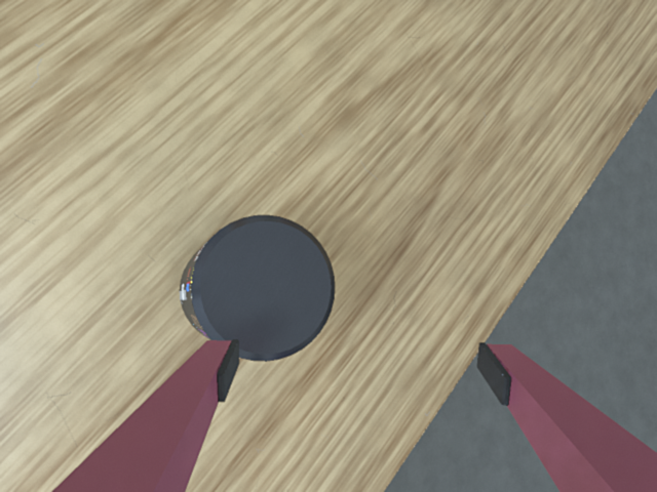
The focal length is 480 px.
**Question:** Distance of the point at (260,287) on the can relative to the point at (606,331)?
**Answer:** ~1713 mm

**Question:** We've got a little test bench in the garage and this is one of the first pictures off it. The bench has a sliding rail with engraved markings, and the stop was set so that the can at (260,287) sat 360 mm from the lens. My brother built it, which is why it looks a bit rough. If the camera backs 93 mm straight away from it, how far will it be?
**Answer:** 453 mm

